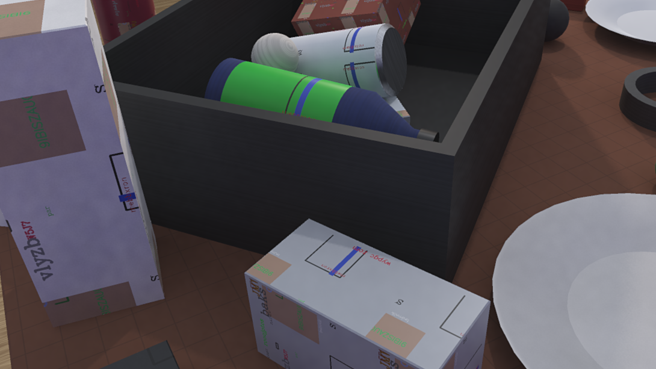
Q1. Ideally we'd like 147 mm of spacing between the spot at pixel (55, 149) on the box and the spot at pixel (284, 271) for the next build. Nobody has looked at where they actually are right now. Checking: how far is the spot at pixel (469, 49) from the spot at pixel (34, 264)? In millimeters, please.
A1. As the crow flies, the spot at pixel (469, 49) to the spot at pixel (34, 264) is 525 mm.

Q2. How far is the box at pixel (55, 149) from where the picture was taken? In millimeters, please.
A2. The distance from the camera to the box at pixel (55, 149) is 358 mm.

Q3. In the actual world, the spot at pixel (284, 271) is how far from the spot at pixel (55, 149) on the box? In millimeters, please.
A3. Going straight from the spot at pixel (55, 149) on the box to the spot at pixel (284, 271) covers 145 mm.

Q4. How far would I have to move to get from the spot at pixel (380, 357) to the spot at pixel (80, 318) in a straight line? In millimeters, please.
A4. The segment joining the spot at pixel (380, 357) and the spot at pixel (80, 318) has a length of 222 mm.

